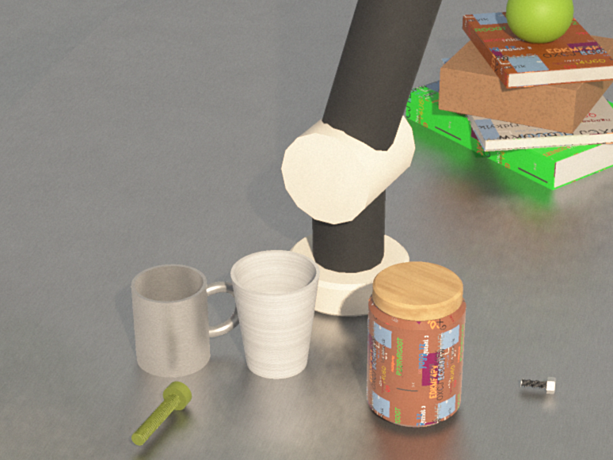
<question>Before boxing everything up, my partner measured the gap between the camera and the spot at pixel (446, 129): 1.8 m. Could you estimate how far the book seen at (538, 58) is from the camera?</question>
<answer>1.7 m</answer>
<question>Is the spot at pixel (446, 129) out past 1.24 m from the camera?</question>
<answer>yes</answer>
